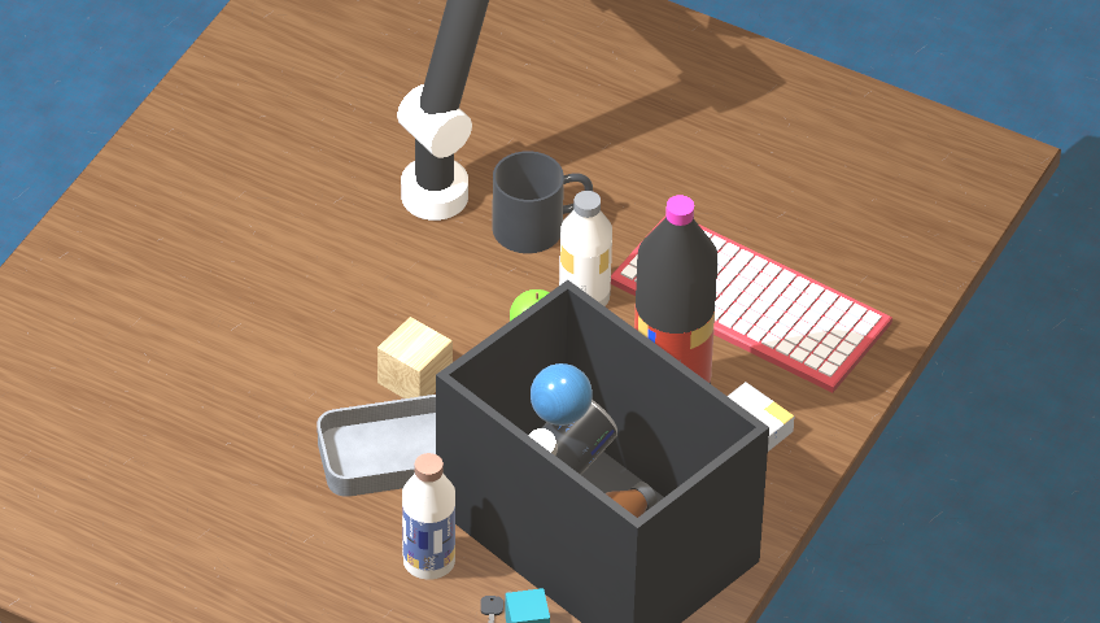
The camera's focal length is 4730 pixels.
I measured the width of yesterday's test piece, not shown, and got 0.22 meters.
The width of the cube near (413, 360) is 0.07 meters.
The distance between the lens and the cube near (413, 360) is 5.27 meters.
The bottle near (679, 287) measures 0.09 meters across.
